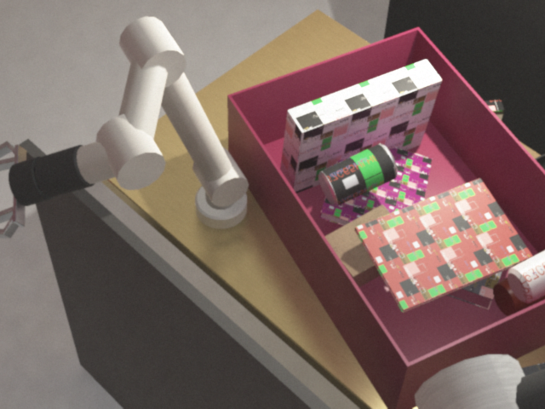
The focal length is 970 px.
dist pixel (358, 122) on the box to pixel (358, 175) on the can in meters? I'd say 0.12 metres.
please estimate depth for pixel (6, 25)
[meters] Approximately 3.01 metres.
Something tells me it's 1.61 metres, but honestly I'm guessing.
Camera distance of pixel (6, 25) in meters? 3.01 metres.
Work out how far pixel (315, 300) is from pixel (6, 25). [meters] 1.77 metres or so.
